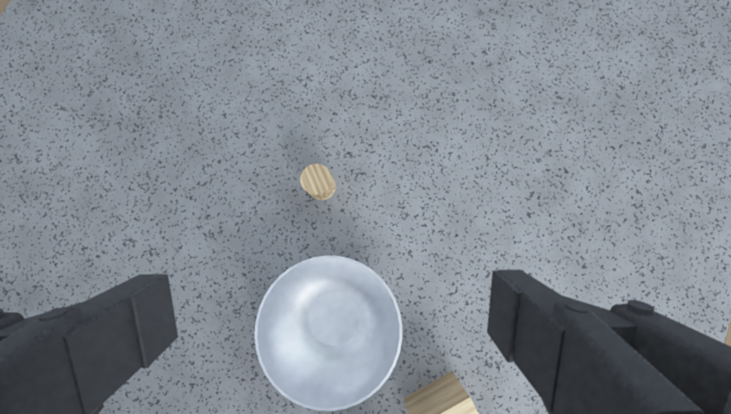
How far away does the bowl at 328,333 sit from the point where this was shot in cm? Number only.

37.2

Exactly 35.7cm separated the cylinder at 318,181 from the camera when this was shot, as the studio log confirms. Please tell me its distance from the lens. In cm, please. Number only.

35.7

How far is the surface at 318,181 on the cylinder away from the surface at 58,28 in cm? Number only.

50.6

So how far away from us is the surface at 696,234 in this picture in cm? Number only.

39.4

